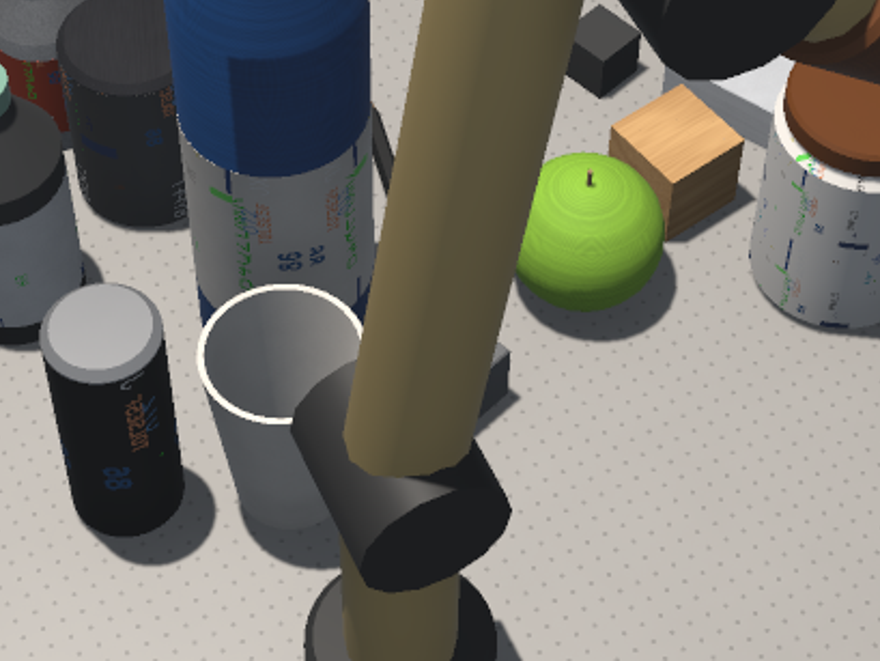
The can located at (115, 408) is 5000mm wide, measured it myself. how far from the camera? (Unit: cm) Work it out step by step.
5000mm can't be right, so I'll go by the picture.
Real size: about 5.1 cm
Edges: (57, 418), (172, 402)
Size in the image = sqrt((172 - 57)^2 + (418 - 402)^2) = 116 px
Focal length: about 2300 px
Distance = focal length * real size / size in the image = 2300 * 5.1 / 116 = 101.1 cm
